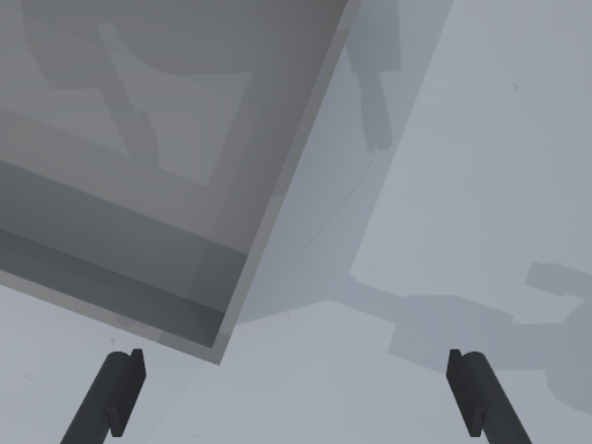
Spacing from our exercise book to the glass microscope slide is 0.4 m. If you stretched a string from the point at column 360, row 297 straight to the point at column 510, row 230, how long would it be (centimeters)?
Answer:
7 cm
